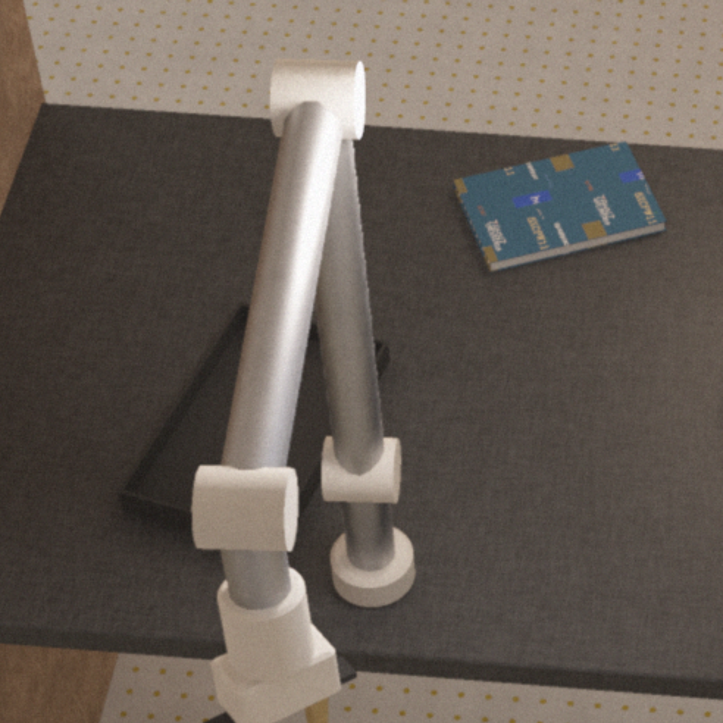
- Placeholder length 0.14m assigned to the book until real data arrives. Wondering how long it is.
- 0.18m
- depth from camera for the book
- 2.5m
